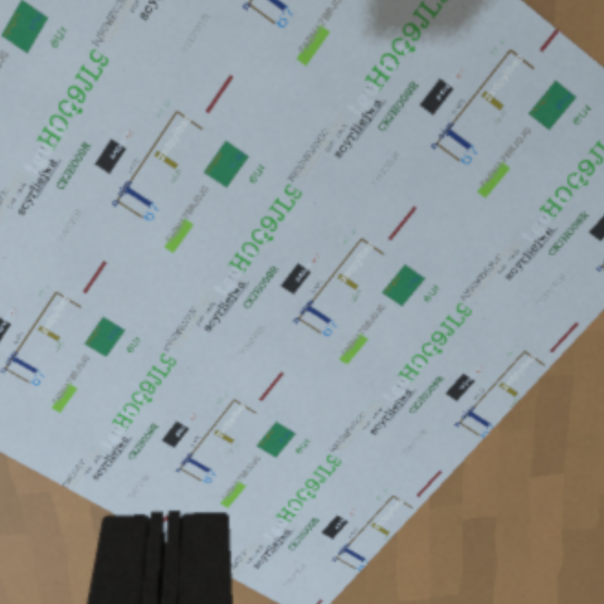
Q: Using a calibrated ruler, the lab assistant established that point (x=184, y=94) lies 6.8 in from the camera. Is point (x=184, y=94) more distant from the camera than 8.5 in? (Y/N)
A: N
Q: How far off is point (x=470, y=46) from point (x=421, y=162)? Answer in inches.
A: I get 1.1 in.
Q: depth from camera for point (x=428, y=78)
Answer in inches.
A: The camera is 7 in from point (x=428, y=78).
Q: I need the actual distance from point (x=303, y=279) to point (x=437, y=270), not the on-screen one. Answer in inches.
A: I get 1.3 in.
